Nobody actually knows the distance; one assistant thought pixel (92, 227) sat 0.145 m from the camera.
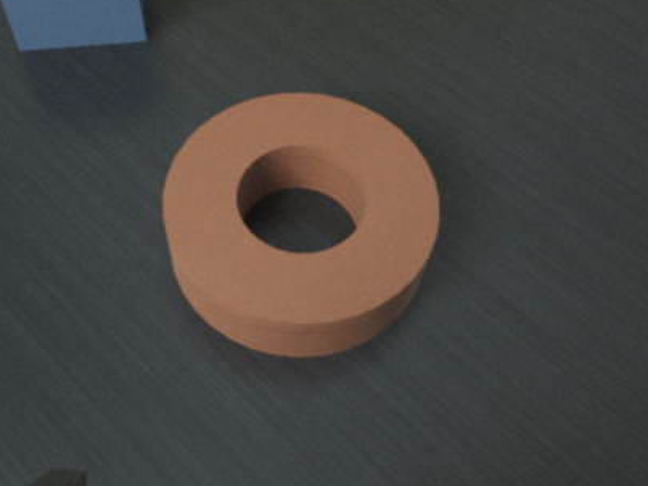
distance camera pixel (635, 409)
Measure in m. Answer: 0.186 m
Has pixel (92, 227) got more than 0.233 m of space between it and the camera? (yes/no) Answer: no
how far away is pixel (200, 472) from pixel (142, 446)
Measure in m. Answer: 0.014 m
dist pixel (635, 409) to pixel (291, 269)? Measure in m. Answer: 0.087 m
